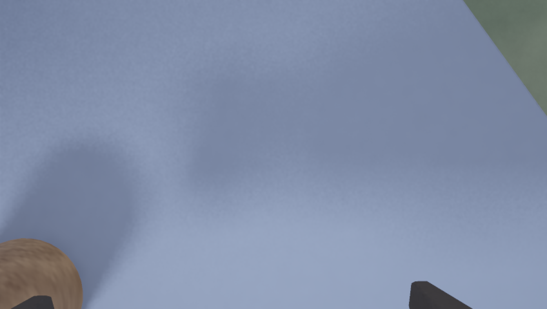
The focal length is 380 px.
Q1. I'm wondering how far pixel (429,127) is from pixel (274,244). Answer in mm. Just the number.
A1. 78

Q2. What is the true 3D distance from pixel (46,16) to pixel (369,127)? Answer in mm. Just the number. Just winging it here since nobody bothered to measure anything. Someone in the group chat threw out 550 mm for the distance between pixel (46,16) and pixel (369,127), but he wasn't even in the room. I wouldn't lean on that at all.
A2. 136

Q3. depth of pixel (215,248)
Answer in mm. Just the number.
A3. 152

